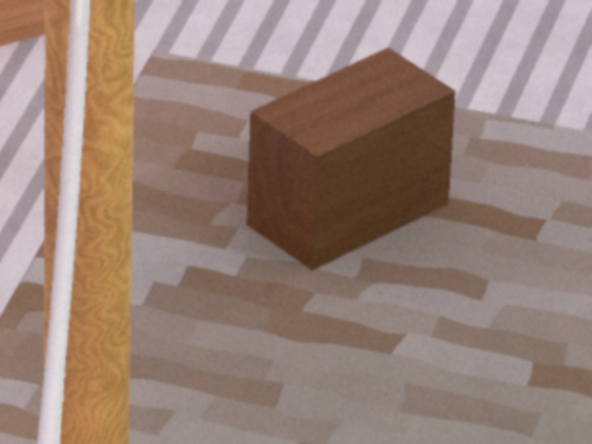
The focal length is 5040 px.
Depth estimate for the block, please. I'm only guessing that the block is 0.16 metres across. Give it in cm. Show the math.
True size ≈ 9.1 cm
Edges: (246, 208), (454, 106)
Size in the image = √((454 − 246)² + (208 − 106)²) = 232 px
Depth = focal length × true size ÷ size in the image = 5040 × 9.1 ÷ 232 = 197.7 cm
